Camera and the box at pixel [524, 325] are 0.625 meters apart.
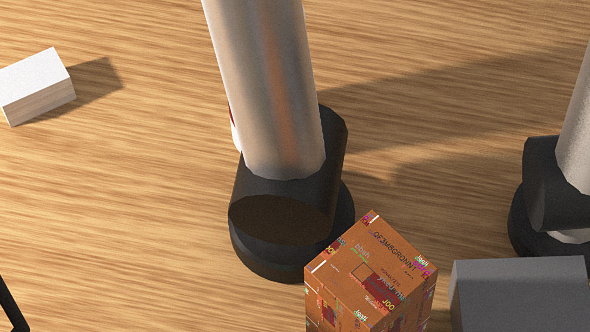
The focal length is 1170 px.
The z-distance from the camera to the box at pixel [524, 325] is 0.625 meters.
